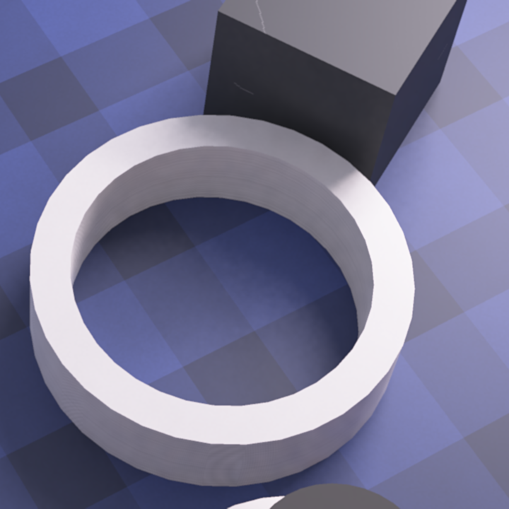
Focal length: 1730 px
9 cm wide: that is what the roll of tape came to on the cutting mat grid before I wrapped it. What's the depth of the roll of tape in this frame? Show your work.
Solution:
Physical size = 9.0 cm, as given
Edges: (30, 300), (413, 300)
Size in the image = 413 − 30 = 383 px
Distance from the camera = focal length × physical size ÷ size in the image = 1730 × 9.0 ÷ 383 = 40.7 cm
